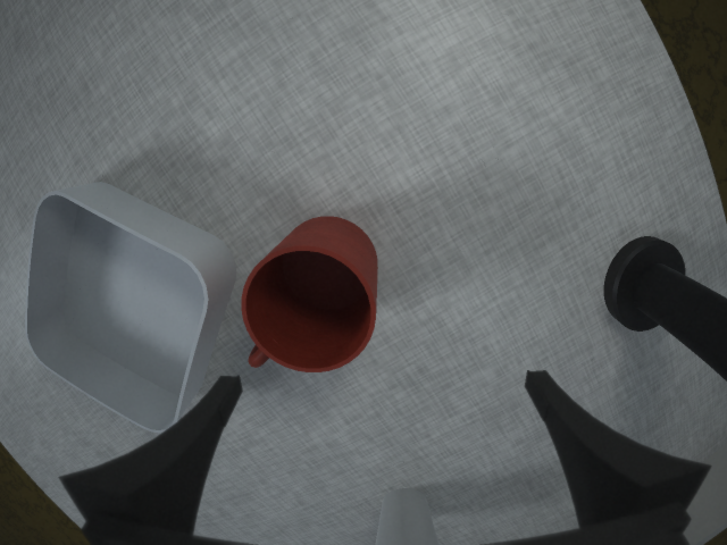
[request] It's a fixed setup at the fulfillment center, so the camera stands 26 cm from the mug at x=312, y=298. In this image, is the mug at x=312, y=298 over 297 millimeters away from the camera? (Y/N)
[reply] N.
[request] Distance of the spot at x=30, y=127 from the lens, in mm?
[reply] 234
